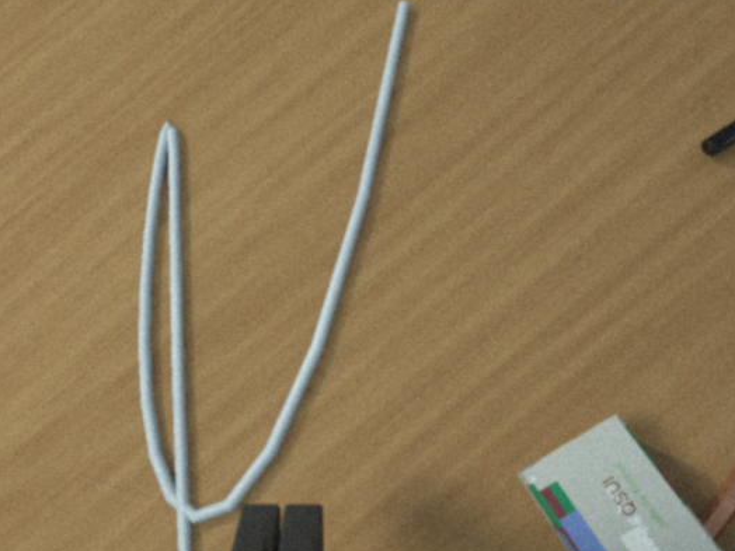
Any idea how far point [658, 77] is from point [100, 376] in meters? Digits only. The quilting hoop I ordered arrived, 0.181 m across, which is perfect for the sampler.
0.214
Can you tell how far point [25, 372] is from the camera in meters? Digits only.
0.217
